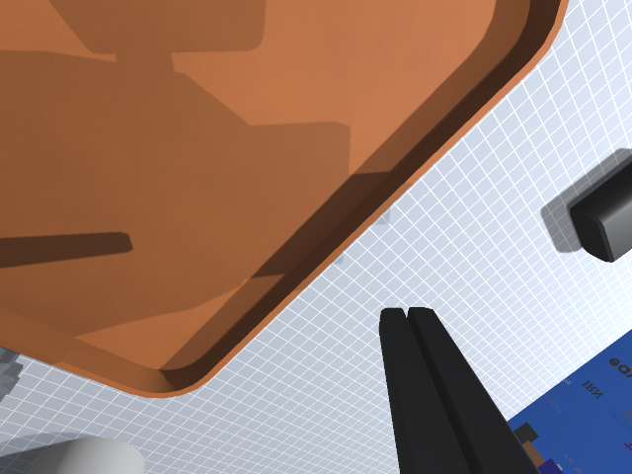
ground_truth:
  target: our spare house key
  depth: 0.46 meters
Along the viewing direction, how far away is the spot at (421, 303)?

About 0.191 meters

